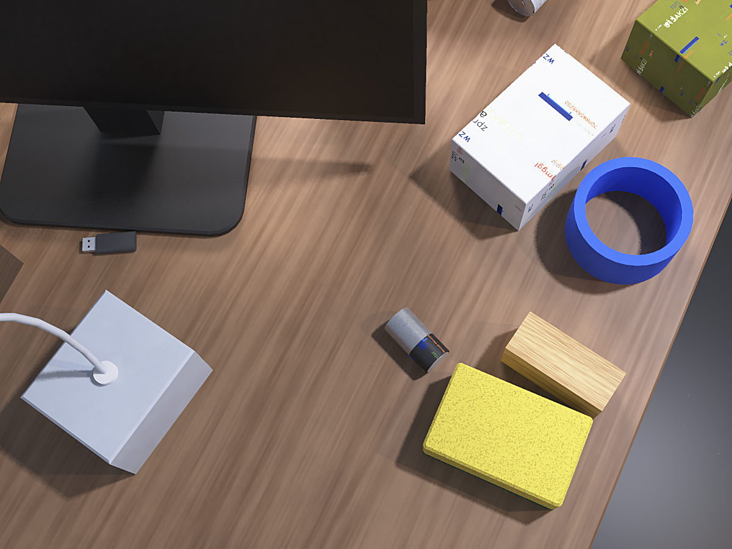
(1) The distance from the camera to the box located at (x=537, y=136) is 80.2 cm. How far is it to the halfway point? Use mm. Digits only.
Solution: 401
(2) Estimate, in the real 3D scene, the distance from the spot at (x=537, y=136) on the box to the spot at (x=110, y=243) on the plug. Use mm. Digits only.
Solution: 402
